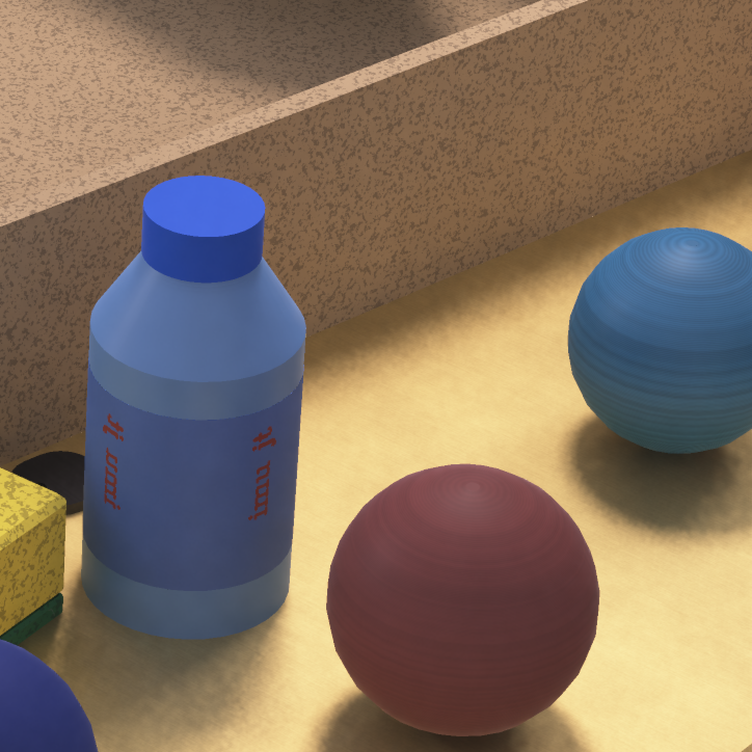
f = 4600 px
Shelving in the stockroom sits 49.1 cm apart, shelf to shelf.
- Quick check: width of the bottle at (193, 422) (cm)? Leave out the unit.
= 5.3
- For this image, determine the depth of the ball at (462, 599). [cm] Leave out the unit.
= 109.5
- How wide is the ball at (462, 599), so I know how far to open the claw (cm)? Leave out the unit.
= 6.6
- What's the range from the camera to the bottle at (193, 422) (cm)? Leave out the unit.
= 113.3
